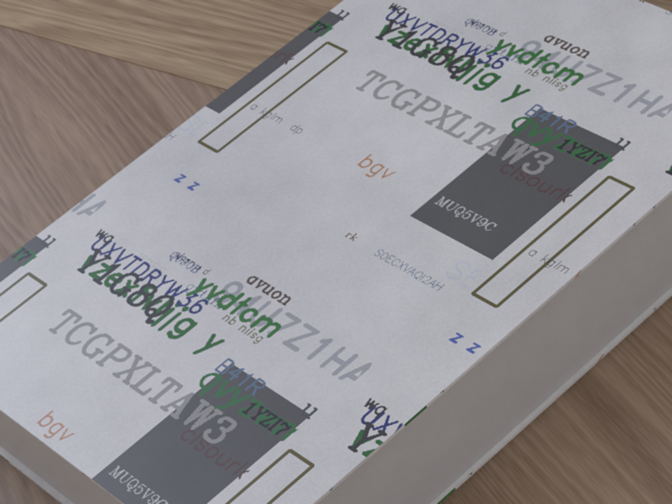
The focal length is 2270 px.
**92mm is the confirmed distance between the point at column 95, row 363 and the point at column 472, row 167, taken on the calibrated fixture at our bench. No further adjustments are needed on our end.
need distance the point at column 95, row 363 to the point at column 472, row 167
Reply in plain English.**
The answer is 92mm.

